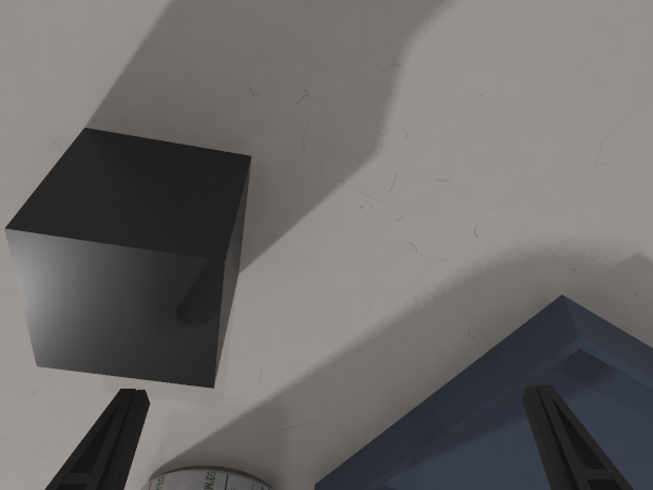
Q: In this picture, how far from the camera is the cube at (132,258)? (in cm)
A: 10.7 centimeters.
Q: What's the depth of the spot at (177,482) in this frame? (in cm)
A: 22.4 centimeters.
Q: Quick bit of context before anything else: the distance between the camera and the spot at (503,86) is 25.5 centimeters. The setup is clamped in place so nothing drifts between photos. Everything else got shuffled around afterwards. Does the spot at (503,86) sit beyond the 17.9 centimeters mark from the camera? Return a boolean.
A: True
